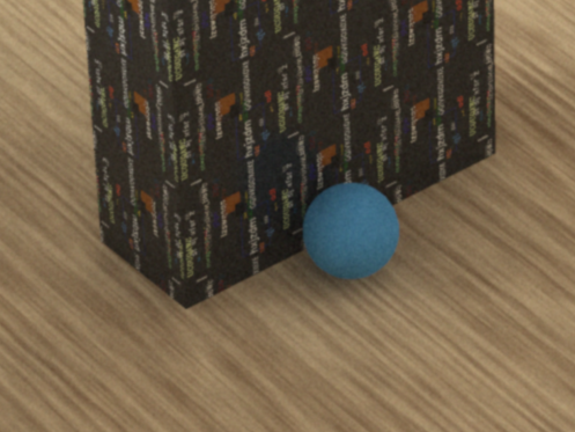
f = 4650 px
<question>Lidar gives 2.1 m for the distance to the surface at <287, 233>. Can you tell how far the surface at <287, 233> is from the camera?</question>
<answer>2.1 m</answer>
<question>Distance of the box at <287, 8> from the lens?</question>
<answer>2.03 m</answer>
